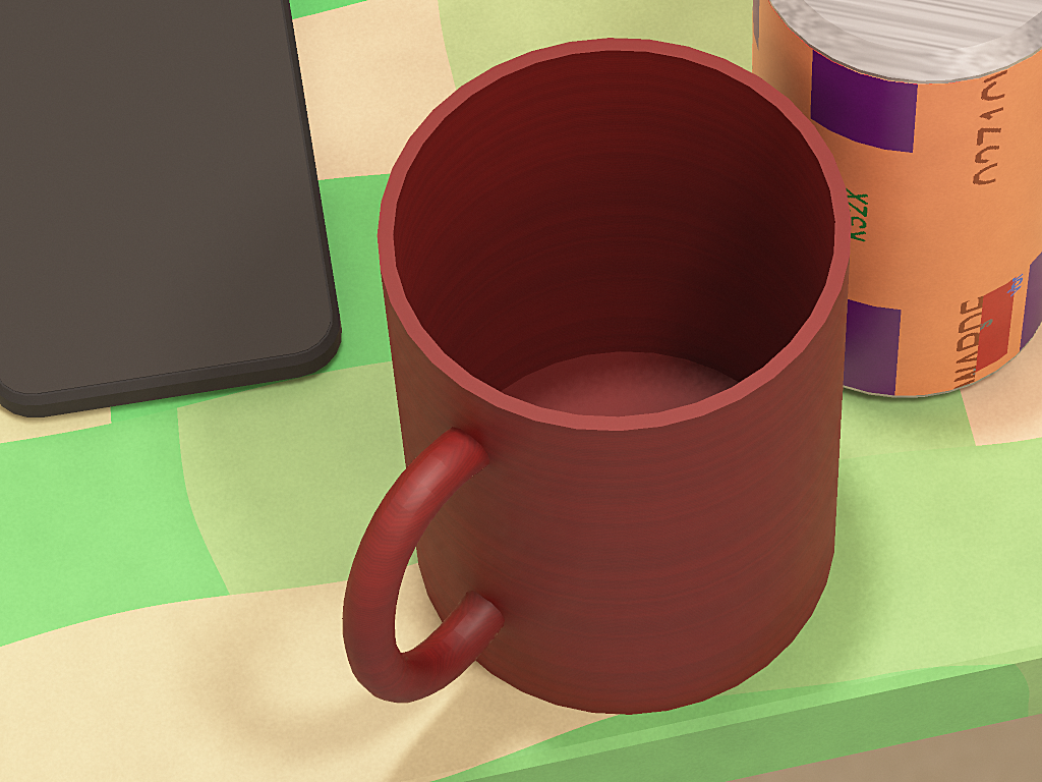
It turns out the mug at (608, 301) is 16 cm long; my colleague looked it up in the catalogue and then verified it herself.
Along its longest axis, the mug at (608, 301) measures 16 cm.
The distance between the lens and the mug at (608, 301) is 94.4 cm.
